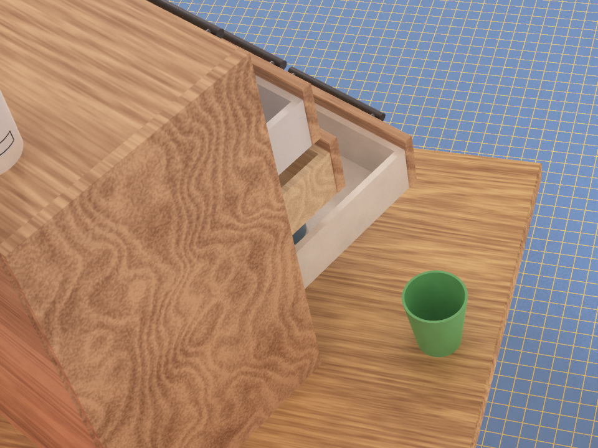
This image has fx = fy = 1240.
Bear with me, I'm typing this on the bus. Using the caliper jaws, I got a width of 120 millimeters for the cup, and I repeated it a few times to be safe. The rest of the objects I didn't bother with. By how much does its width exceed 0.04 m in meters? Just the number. 0.08
